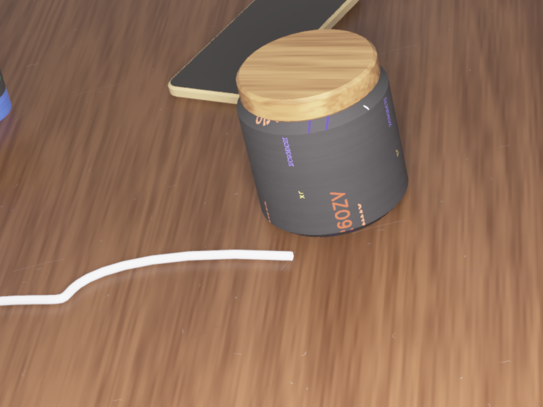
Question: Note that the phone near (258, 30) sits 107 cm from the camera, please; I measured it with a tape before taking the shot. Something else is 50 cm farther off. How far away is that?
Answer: 157 cm.

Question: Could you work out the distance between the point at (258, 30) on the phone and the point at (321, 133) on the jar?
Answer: 22.3 cm.

